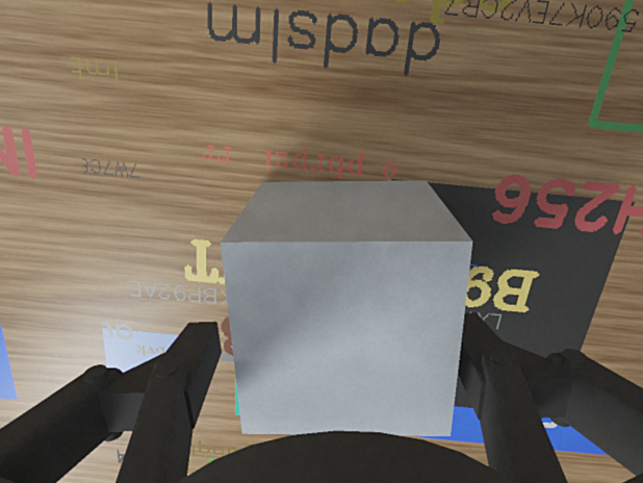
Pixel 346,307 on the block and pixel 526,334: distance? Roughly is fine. 9 centimeters.
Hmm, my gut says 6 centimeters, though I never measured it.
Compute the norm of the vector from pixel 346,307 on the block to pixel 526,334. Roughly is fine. 9 centimeters.
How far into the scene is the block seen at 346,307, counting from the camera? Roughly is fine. 9 centimeters.
